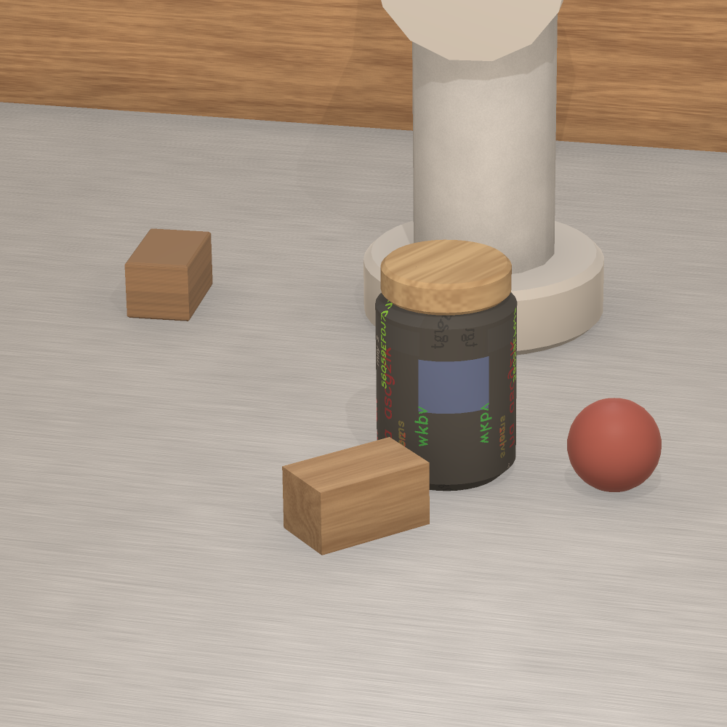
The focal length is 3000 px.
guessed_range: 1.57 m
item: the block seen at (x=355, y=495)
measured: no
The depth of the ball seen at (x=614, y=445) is 1.34 m.
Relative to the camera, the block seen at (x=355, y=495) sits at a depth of 1.31 m.
